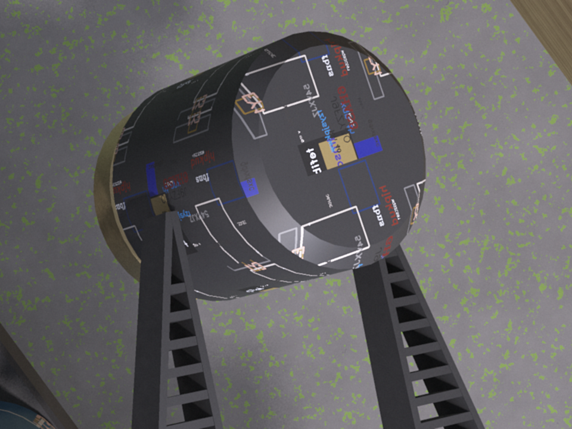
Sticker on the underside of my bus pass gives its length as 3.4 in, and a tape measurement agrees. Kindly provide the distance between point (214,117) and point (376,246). 2.6 in
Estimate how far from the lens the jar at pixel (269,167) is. 24.5 in
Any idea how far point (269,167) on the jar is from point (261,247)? 1.1 in
